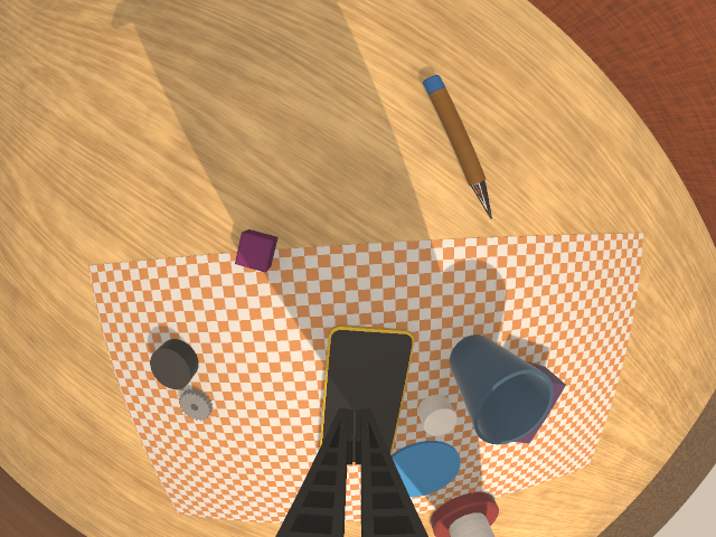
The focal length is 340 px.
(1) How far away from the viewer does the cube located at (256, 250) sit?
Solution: 23.6 cm
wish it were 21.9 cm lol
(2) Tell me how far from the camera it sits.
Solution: 23.6 cm
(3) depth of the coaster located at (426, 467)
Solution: 31.6 cm
